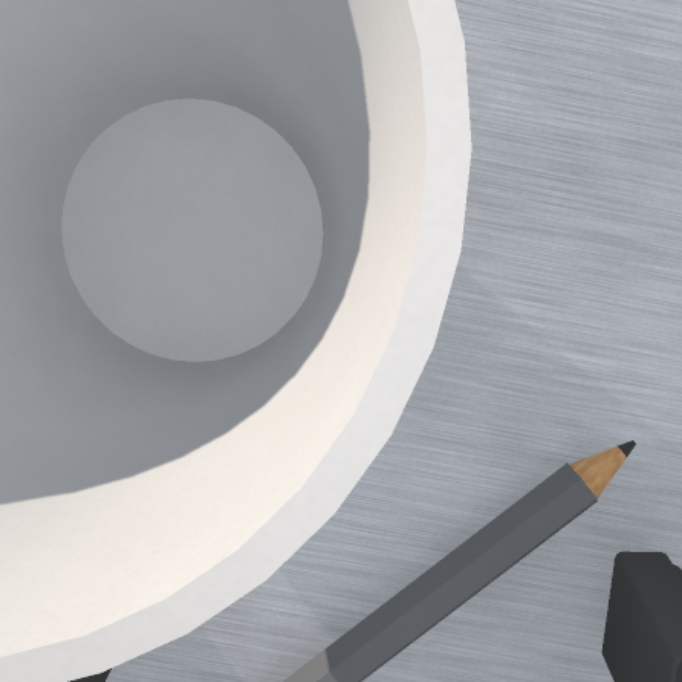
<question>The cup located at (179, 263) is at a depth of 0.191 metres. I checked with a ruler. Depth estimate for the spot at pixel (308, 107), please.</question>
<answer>The depth is 0.143 metres.</answer>
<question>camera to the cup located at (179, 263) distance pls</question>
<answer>The camera is 0.191 metres from the cup located at (179, 263).</answer>
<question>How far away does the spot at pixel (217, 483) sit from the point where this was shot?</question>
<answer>It's 0.096 metres away.</answer>
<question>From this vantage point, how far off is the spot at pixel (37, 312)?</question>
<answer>The depth is 0.17 metres.</answer>
